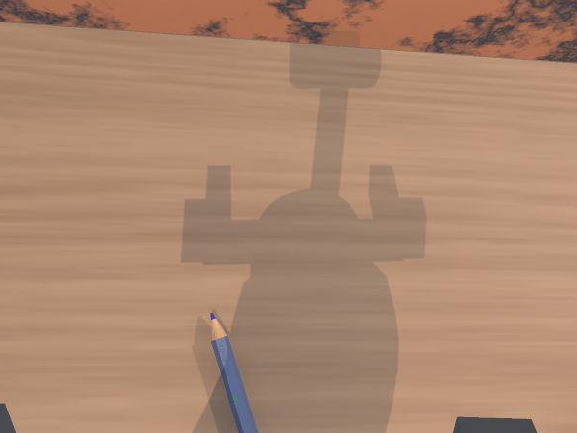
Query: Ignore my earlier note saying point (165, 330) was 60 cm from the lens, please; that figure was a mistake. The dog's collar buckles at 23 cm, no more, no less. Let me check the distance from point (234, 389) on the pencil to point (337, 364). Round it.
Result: ~7 cm
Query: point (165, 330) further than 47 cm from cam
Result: nope
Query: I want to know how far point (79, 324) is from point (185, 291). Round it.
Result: ~6 cm
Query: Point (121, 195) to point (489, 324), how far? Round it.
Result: ~25 cm
